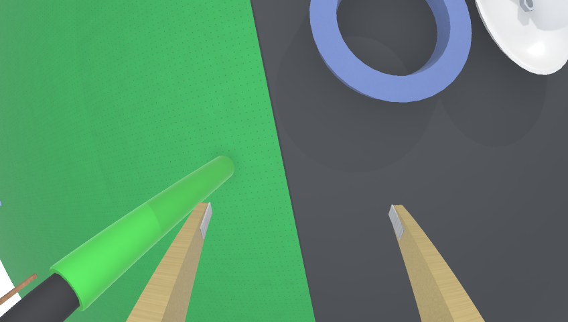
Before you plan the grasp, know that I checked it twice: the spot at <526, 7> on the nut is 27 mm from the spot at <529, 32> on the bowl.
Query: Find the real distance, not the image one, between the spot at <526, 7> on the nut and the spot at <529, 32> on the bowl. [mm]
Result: 27
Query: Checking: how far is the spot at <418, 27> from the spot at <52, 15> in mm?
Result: 2265
